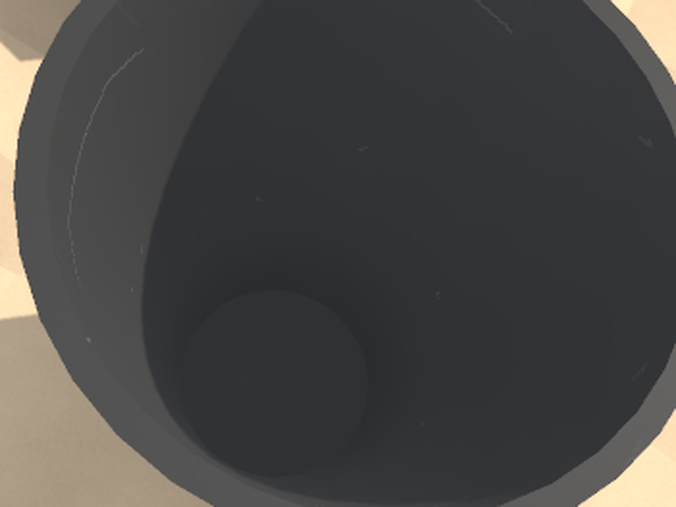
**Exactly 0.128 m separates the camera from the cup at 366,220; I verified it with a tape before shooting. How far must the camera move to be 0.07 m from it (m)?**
It works out to 0.058 m.

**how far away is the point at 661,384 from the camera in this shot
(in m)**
Along the camera's viewing axis, the point at 661,384 is 0.065 m out.

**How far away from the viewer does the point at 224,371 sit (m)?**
The depth of the point at 224,371 is 0.152 m.

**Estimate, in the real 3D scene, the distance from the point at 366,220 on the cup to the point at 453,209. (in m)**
As the crow flies, the point at 366,220 on the cup to the point at 453,209 is 0.02 m.

